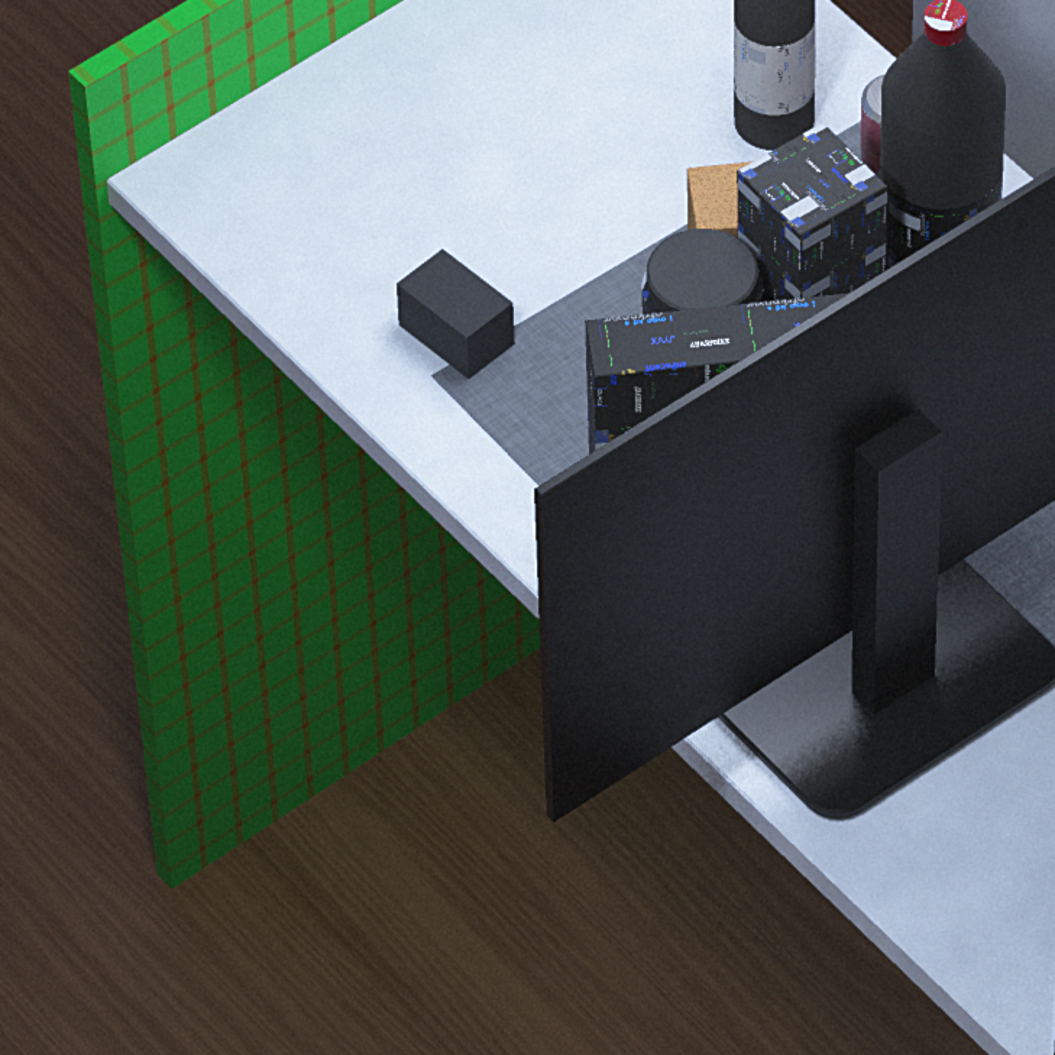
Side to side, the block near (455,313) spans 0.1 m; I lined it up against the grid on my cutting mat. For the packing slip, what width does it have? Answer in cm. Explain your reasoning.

Real size ≈ 10.0 cm (as stated)
Answer: 10.0 cm
